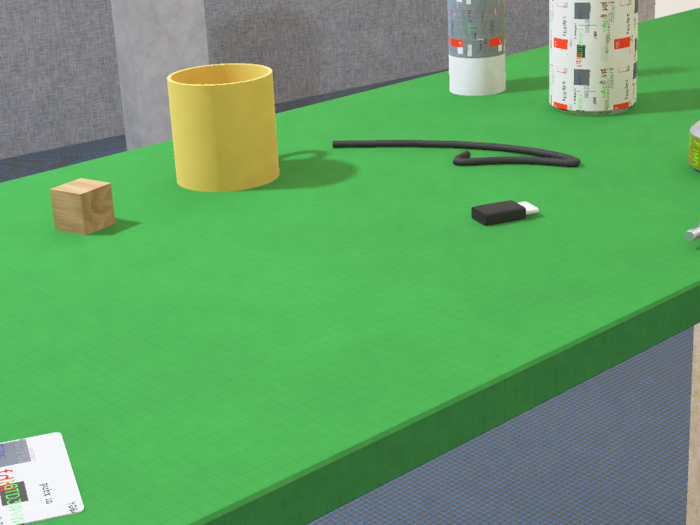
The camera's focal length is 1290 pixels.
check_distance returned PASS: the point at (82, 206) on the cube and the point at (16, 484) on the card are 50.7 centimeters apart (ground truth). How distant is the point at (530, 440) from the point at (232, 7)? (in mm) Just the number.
3959
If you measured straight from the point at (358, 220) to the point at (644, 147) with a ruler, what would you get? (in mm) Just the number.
401
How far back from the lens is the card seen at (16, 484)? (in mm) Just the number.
817
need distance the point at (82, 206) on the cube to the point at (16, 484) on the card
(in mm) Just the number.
507
